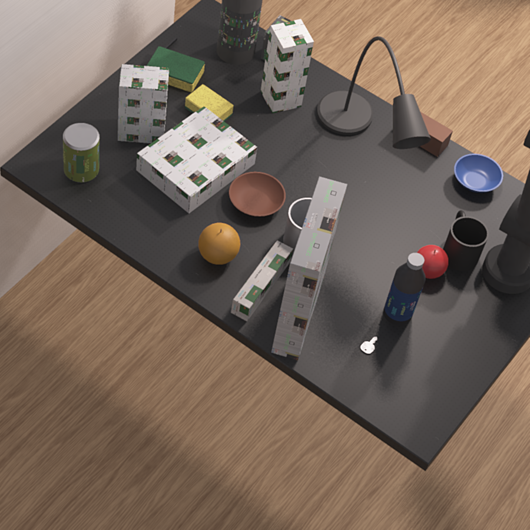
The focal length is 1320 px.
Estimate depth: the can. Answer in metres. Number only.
2.66
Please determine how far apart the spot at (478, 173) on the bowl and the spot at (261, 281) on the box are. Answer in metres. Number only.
0.59
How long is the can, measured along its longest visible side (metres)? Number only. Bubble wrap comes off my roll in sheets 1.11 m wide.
0.12
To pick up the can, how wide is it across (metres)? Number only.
0.07
